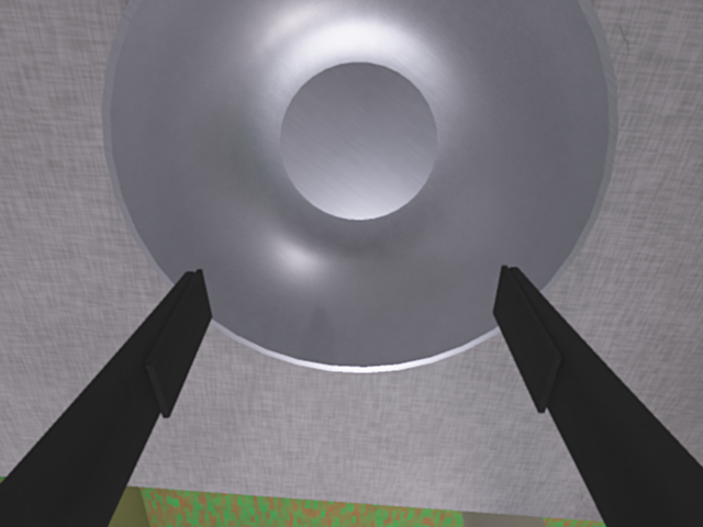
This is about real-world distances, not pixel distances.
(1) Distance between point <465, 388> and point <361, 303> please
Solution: 11.3 centimetres.
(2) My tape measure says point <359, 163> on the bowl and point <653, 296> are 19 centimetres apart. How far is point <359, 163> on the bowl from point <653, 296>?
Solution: 19 centimetres.
